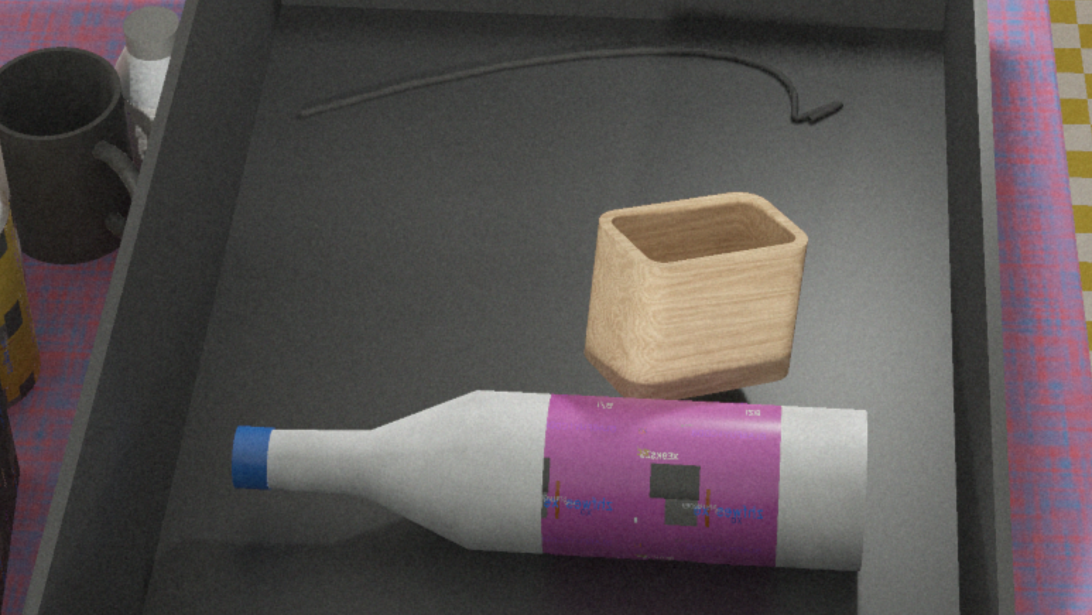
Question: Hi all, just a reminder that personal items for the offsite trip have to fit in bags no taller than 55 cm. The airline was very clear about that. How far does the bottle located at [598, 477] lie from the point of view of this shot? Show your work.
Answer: True size ≈ 7.4 cm
Endpoints: (545, 553), (553, 395)
Apparent size = √((553 - 545)² + (553 - 395)²) = 158 px
Focal length ≈ 2890 px
Distance from the camera = focal length · true size / apparent size = 2890 · 7.4 / 158 = 135.4 cm
